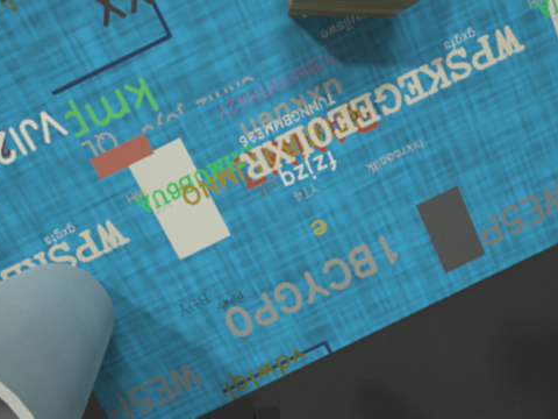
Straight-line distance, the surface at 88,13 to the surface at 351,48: 10 centimeters.
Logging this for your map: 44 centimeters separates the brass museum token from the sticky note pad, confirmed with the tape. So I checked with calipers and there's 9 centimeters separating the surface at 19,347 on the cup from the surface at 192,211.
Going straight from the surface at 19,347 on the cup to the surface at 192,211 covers 9 centimeters.
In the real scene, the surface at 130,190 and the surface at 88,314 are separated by 5 centimeters, point to point.
